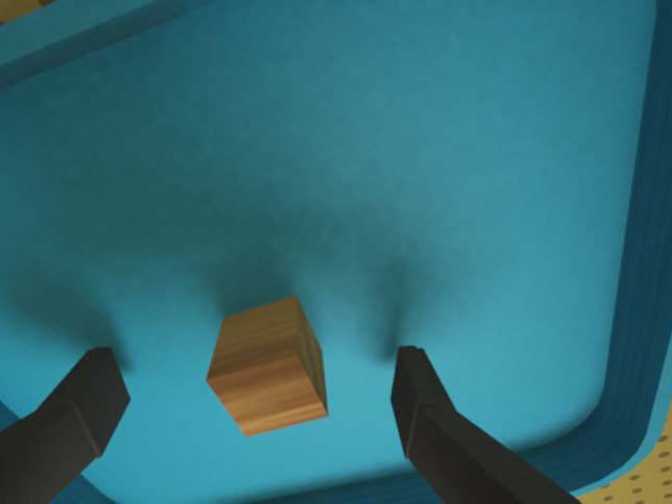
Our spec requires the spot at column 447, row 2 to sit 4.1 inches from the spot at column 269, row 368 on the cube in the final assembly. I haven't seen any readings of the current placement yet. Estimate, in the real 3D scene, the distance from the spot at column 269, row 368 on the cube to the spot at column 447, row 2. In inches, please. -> around 3.7 inches
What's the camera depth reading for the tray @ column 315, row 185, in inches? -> around 3.7 inches
